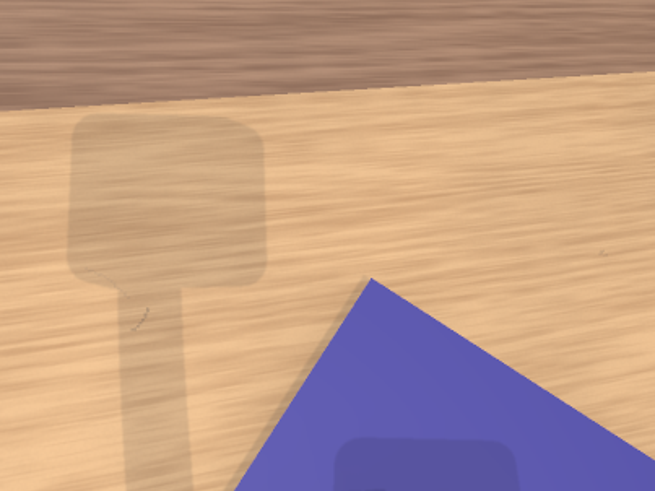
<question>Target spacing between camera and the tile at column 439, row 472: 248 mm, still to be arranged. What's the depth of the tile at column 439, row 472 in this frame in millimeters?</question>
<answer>192 mm</answer>
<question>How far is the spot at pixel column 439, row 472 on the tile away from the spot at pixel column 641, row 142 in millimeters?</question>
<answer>131 mm</answer>
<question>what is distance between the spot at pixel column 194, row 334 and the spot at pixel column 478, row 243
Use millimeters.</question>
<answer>85 mm</answer>
